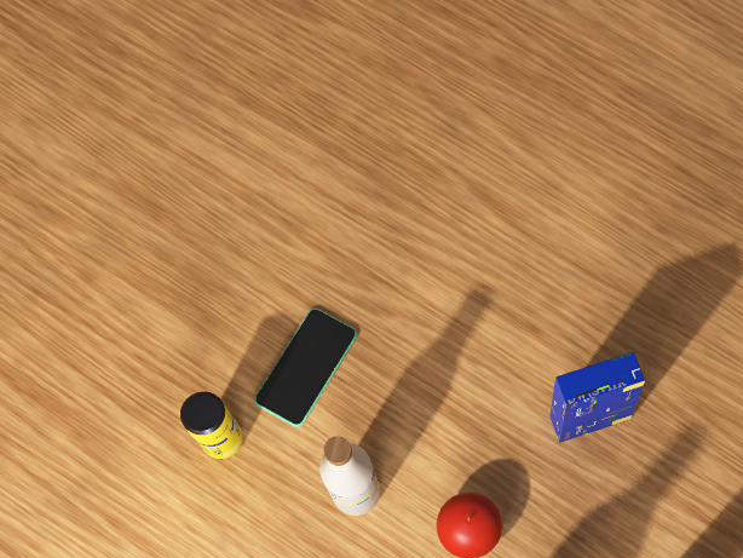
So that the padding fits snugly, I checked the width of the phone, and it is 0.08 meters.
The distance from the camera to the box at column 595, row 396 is 1.78 meters.
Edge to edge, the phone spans 0.08 meters.
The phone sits 1.99 meters from the camera.
